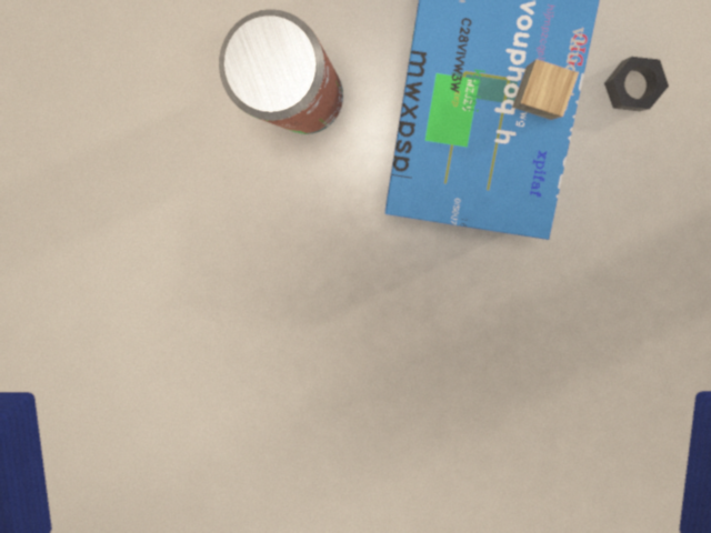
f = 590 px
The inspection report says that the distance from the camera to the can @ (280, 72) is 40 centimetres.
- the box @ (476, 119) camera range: 47 centimetres
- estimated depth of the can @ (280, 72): 40 centimetres
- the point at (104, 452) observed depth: 65.8 centimetres
